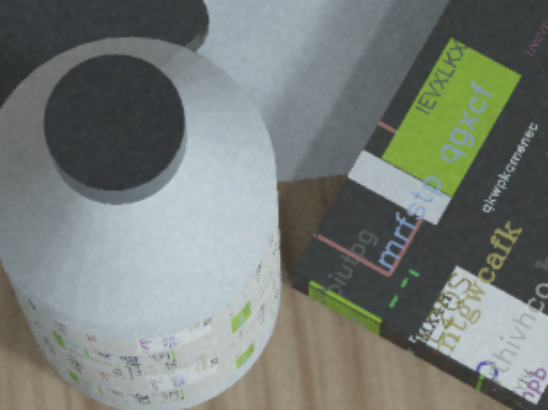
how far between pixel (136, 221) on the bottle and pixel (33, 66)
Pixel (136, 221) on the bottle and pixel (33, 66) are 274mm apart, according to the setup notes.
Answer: 274mm
